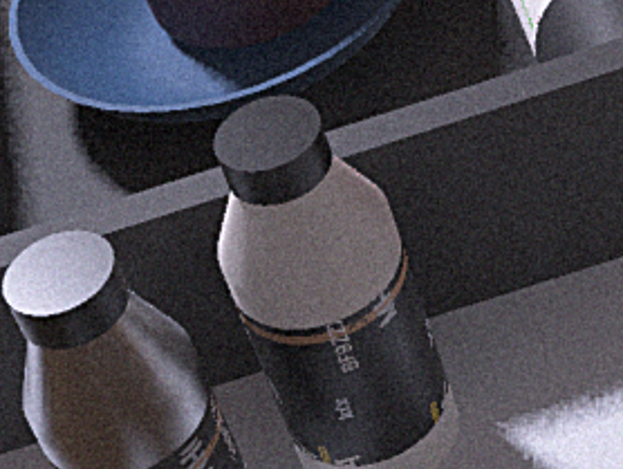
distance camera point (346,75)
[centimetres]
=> It's 81 cm away.
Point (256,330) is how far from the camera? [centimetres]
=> Somewhere near 63 cm.
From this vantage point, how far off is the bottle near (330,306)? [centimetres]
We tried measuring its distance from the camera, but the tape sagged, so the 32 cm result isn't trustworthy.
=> It's about 62 cm away.
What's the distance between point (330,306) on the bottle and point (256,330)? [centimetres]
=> Roughly 3 cm in a straight line.
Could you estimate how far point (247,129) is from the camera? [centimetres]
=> 61 cm or so.
